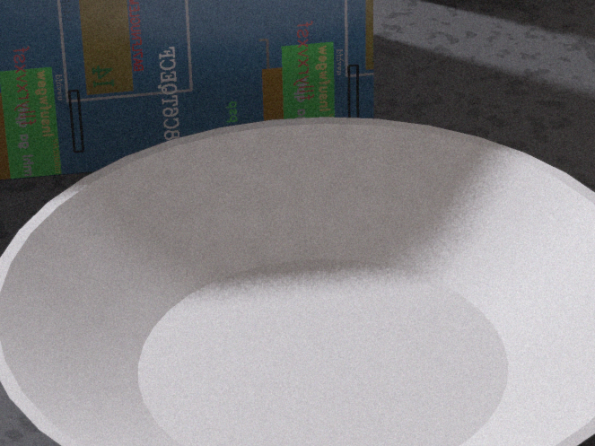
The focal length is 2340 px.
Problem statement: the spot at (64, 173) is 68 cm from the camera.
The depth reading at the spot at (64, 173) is 68 cm.
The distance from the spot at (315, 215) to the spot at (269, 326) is 4.4 cm.
